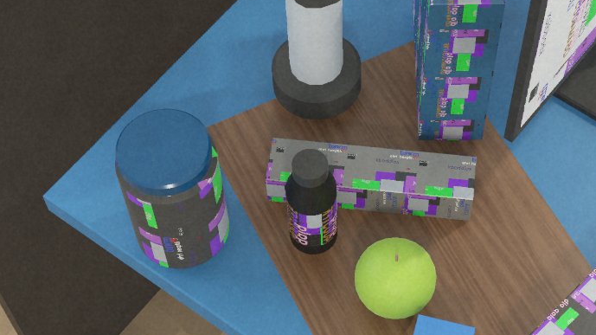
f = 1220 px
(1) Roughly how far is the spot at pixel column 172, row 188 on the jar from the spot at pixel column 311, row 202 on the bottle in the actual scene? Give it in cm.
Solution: 12 cm
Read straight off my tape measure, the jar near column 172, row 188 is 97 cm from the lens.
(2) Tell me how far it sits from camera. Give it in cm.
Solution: 97 cm
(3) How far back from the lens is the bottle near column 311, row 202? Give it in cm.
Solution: 102 cm
